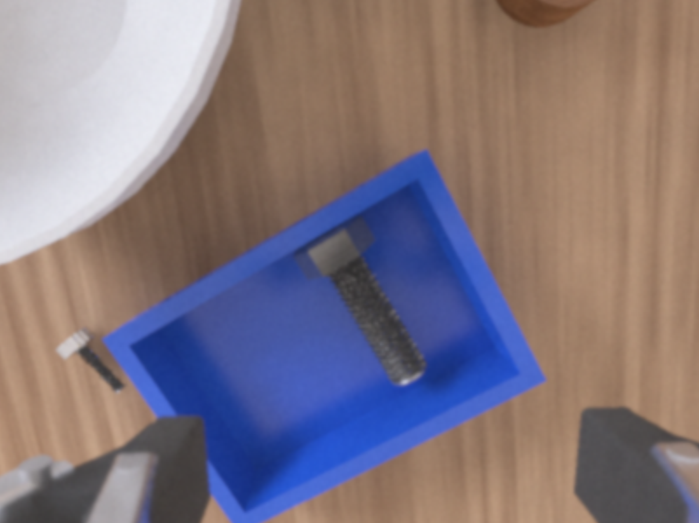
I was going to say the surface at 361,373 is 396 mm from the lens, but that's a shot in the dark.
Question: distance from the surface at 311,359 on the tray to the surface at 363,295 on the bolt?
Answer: Approximately 42 mm.

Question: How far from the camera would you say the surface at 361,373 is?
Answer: Its depth is about 196 mm.

